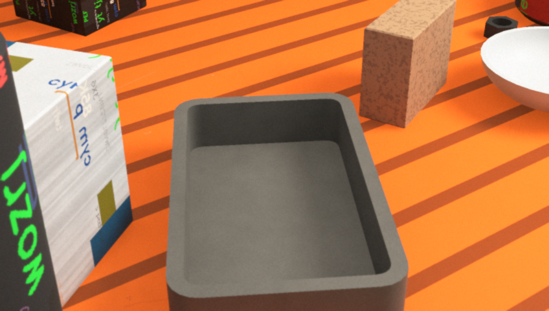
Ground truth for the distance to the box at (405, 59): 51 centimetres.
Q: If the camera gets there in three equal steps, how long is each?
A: 17 centimetres
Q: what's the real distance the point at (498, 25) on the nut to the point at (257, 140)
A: 26.2 centimetres
